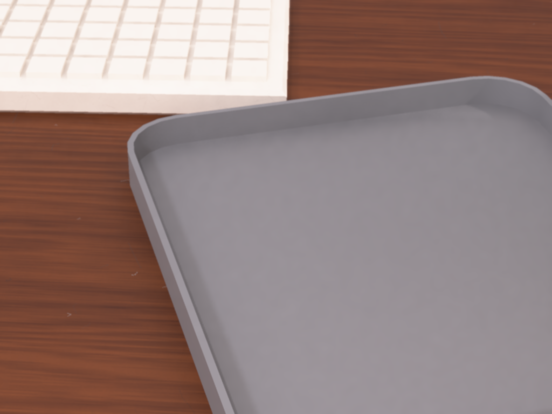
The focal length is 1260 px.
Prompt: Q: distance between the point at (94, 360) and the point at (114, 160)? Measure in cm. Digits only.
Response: 13.5

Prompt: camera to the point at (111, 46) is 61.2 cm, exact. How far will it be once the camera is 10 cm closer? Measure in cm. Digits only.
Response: 51.2

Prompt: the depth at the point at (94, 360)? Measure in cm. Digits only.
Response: 43.8

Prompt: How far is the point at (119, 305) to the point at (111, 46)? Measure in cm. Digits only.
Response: 18.8

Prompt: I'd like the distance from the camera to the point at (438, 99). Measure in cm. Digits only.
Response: 58.4

